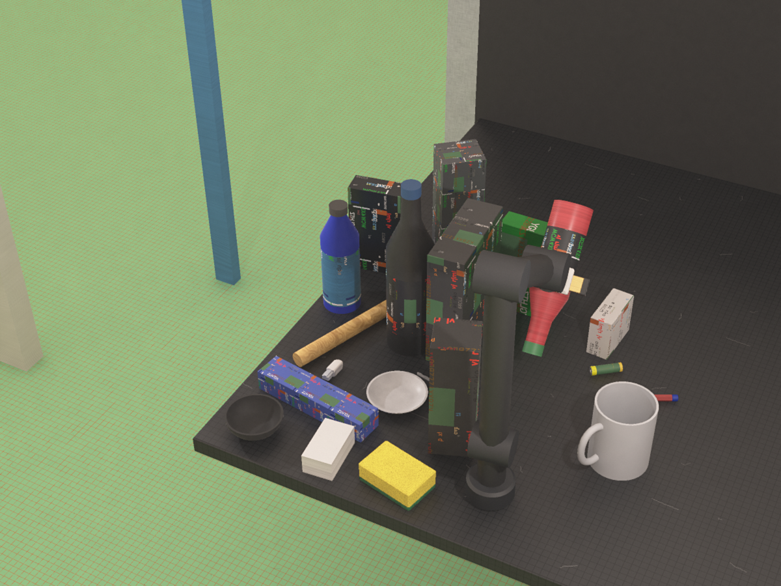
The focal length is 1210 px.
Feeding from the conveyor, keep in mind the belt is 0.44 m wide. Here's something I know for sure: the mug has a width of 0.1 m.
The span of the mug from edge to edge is 0.1 m.
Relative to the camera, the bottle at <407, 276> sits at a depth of 2.08 m.
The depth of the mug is 1.9 m.
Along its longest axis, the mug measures 0.16 m.
